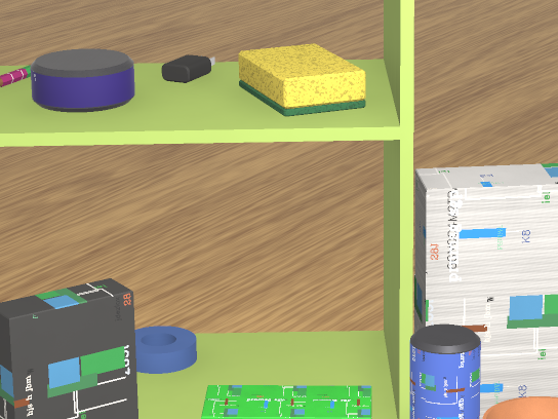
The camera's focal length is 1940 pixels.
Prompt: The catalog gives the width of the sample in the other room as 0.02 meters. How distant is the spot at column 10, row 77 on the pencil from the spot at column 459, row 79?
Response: 1.21 meters

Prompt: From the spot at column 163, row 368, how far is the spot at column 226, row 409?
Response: 0.23 meters

